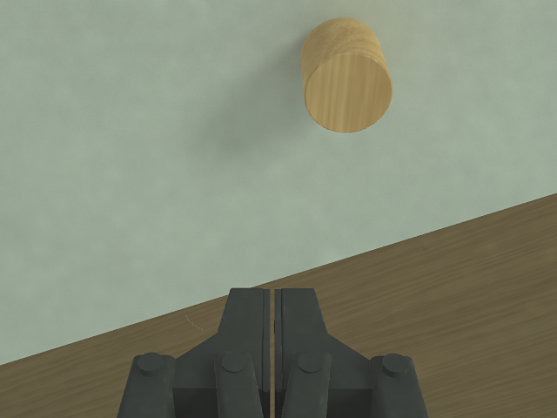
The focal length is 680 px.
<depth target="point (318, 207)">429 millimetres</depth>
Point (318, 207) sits 429 millimetres from the camera.
